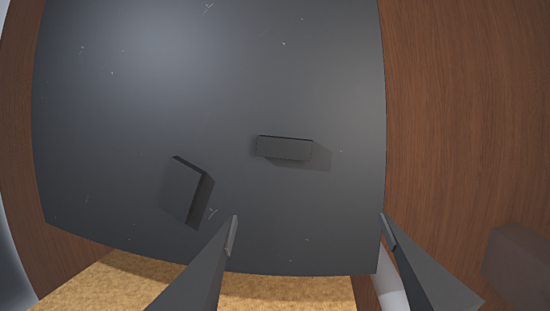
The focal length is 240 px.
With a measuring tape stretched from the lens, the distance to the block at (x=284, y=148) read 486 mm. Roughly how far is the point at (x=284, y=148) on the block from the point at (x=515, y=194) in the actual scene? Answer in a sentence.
I get 2140 mm.
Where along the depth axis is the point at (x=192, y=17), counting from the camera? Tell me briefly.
Depth: 514 mm.
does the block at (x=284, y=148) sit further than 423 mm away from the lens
Yep.
